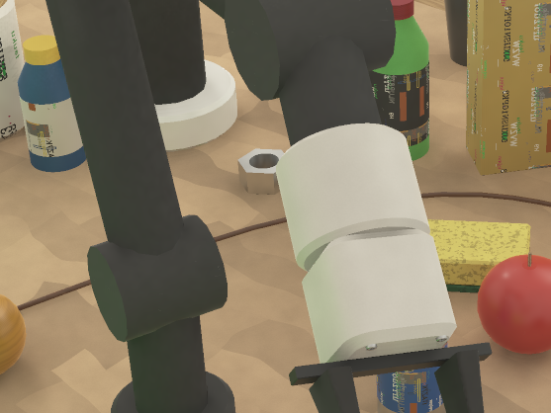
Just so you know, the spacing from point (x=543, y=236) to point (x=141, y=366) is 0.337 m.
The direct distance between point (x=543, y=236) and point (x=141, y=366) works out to 0.337 m.
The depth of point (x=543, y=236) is 1.021 m.
